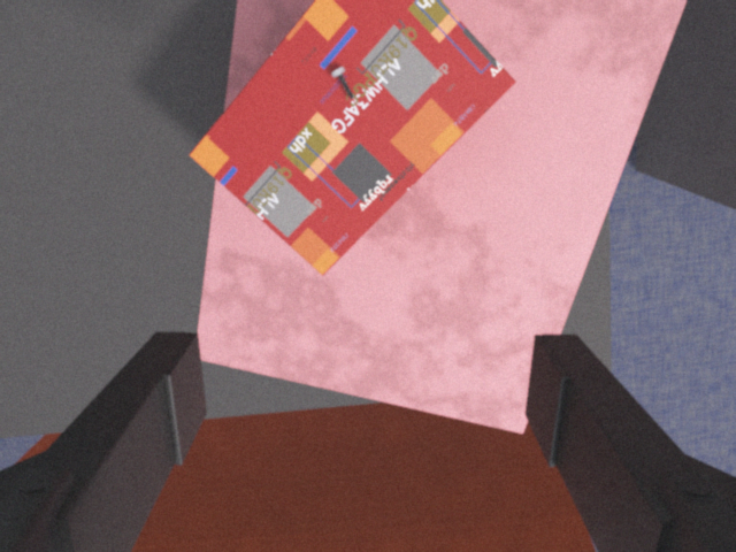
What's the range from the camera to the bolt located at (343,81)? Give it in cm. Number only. 28.3
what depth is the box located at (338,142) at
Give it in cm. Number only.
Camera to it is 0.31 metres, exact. 31
